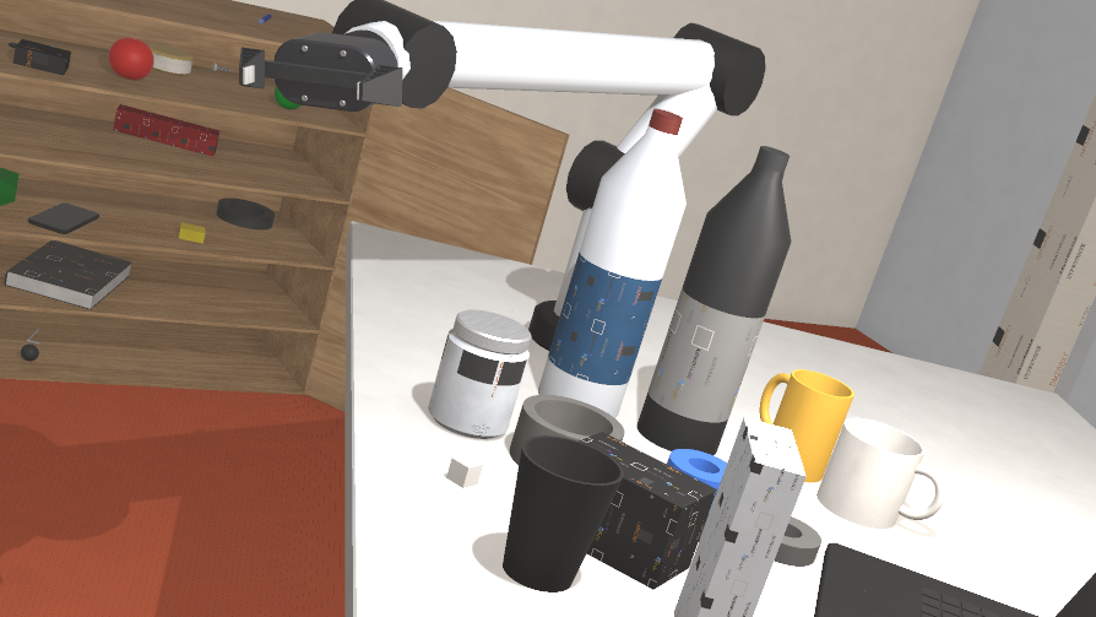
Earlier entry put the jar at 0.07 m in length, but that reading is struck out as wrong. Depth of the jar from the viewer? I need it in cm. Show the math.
True size ≈ 11.7 cm
Endpoints: (463, 434), (497, 314)
Size in the image = sqrt((497 - 463)^2 + (434 - 314)^2) = 125 px
Focal length ≈ 1510 px
Depth = focal length * true size / size in the image = 1510 * 11.7 / 125 = 141.3 cm
